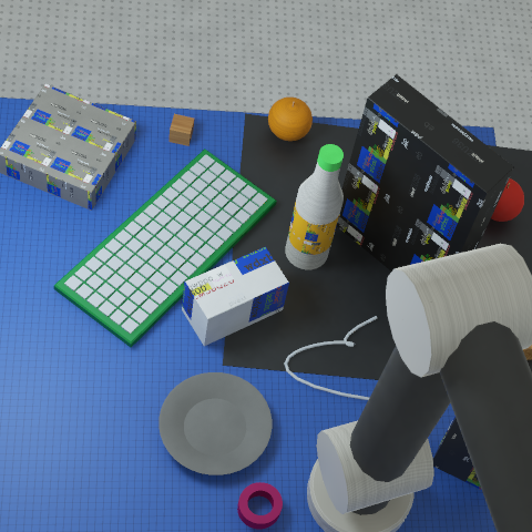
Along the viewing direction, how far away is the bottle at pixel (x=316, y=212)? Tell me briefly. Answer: Estimated at 5.4 ft.
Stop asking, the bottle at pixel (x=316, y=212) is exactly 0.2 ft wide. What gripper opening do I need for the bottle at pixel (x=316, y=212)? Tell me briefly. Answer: From what you told me, 0.2 ft.
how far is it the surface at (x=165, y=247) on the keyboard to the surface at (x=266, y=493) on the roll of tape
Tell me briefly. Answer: It comes to 1.3 ft.
